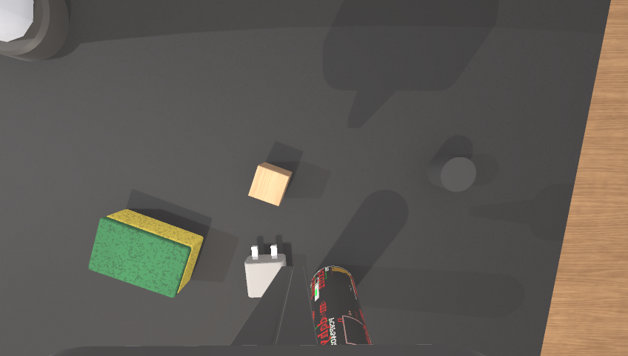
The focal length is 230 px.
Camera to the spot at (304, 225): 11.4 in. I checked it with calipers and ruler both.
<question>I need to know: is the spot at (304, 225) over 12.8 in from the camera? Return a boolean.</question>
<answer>false</answer>
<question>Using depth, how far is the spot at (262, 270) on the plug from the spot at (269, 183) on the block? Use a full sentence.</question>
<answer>Taking depth into account, the spot at (262, 270) on the plug and the spot at (269, 183) on the block are 4.4 in apart.</answer>
